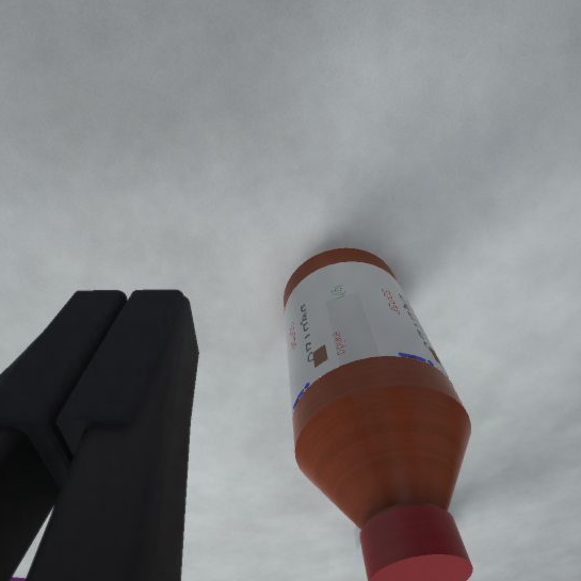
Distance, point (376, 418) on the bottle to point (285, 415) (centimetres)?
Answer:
16.7 centimetres
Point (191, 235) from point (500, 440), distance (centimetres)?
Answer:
roughly 28.9 centimetres
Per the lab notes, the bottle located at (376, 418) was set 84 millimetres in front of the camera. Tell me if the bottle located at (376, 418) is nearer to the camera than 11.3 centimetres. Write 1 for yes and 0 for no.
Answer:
1
